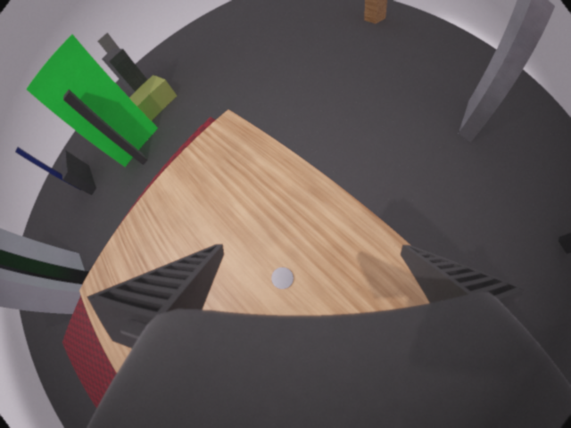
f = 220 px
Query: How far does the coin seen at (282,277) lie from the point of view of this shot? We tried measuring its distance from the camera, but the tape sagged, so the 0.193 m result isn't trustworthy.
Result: Roughly 0.206 m.
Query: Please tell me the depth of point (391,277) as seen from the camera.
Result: It's 0.189 m away.
